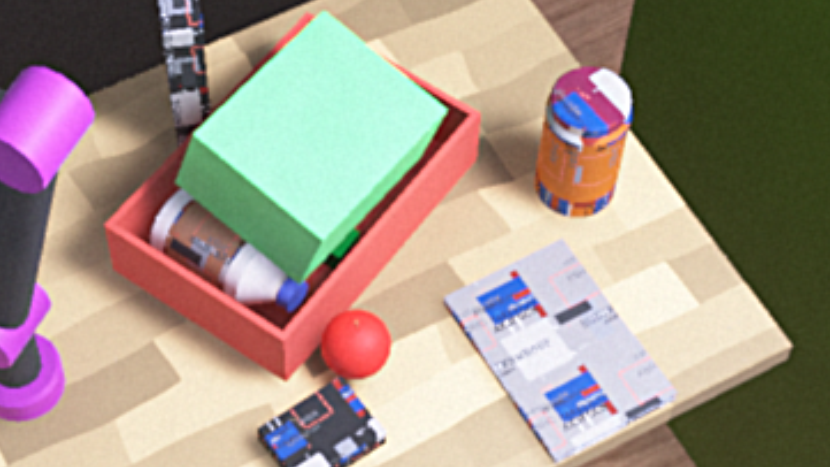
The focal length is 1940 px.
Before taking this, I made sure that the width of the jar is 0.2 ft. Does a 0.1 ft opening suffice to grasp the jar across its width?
No.
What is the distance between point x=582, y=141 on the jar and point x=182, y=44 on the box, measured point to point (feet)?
Going straight from point x=582, y=141 on the jar to point x=182, y=44 on the box covers 1 ft.
